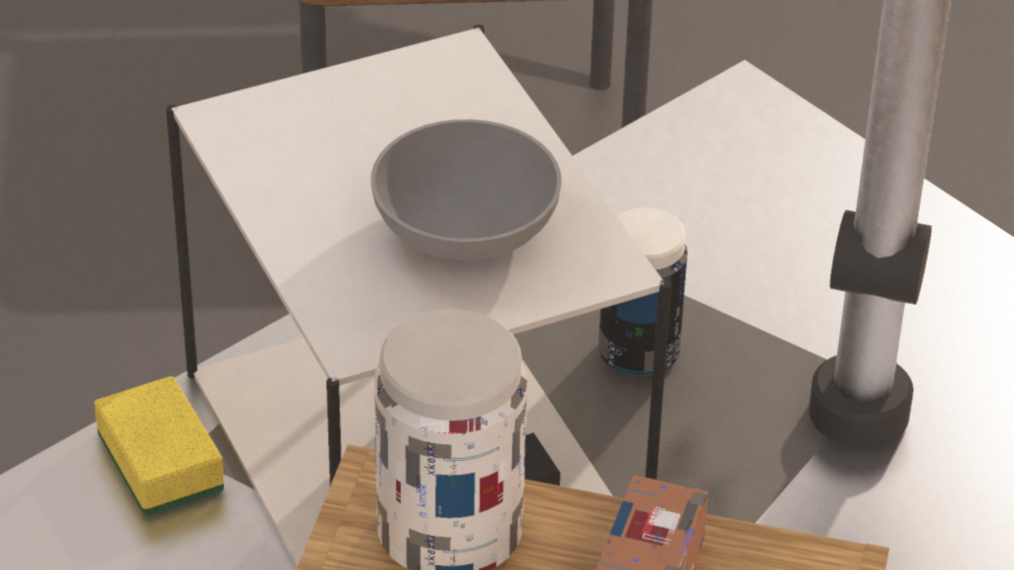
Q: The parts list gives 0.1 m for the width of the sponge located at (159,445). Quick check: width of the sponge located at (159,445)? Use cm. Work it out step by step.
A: Actual size ≈ 10.0 cm (from the question)
No estimate is needed, so the answer is 10.0 cm.
